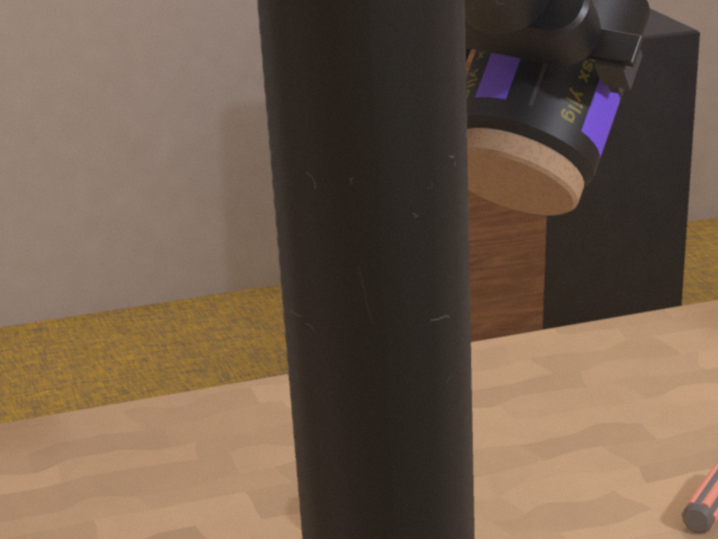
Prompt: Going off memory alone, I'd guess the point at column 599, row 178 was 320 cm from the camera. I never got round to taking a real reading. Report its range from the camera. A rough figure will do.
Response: around 342 cm

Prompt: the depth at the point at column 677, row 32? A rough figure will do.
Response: around 337 cm

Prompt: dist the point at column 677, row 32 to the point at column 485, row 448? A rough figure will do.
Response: around 212 cm

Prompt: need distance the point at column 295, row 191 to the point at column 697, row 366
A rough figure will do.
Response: around 92 cm

